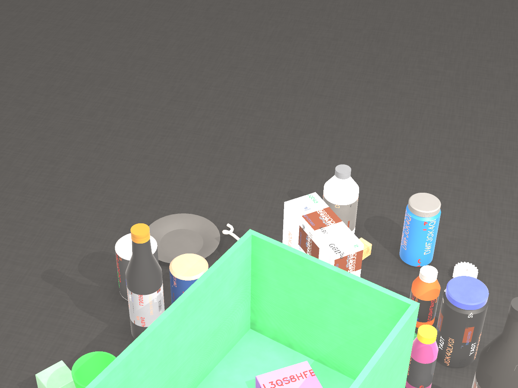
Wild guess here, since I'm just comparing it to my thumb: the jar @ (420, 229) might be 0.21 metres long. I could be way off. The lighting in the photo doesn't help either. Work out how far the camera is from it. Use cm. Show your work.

Physical size ~ 14.4 cm
Edge pixels: (415, 266), (426, 192)
Apparent size = sqrt((426 - 415)**2 + (266 - 192)**2) = 75 px
Focal length ~ 910 px
Distance = focal length * physical size / apparent size = 910 * 14.4 / 75 = 174.7 cm
